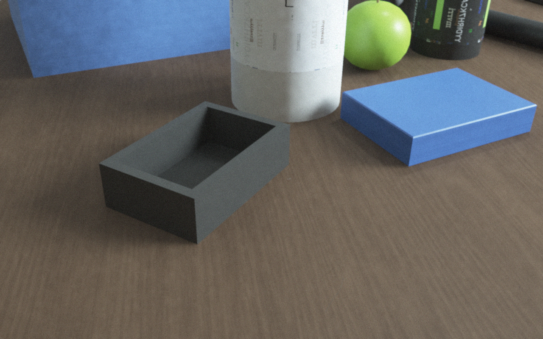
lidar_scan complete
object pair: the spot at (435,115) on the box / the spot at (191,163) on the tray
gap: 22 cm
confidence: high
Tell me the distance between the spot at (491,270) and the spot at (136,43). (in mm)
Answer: I get 482 millimeters.
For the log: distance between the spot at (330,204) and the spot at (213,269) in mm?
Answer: Straight line: 114 millimeters.
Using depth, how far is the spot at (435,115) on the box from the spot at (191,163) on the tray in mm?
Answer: The answer is 220 millimeters.
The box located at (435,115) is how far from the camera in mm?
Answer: The camera is 519 millimeters from the box located at (435,115).
